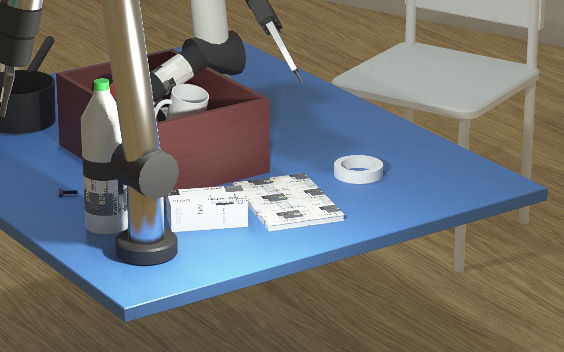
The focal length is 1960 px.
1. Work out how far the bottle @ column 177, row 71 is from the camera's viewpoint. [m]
I'd estimate 4.23 meters.
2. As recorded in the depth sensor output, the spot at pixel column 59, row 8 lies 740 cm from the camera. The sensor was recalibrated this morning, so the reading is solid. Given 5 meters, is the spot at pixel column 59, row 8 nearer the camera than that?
no
